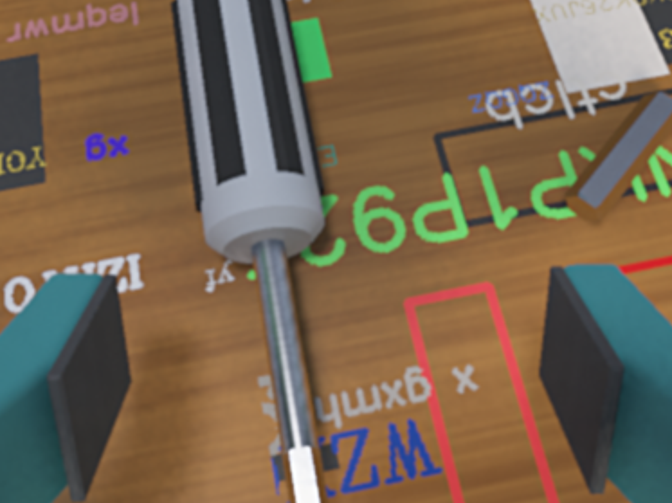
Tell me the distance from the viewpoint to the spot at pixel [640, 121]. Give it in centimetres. About 16.1 cm
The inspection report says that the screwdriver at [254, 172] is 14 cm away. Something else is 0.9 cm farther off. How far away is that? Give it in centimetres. 14.9 cm
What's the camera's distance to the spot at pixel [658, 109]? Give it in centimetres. About 16.2 cm
